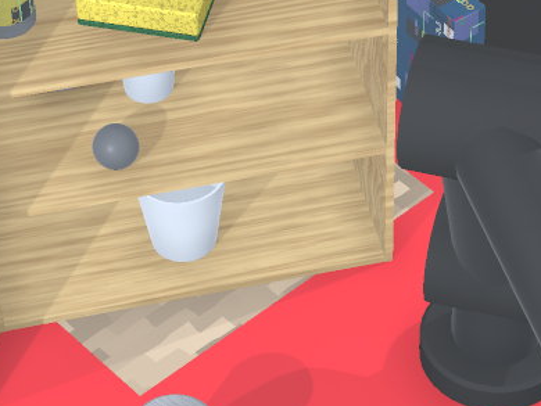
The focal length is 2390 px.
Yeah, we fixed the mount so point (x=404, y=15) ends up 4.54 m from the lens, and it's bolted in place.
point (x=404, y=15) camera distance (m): 4.54
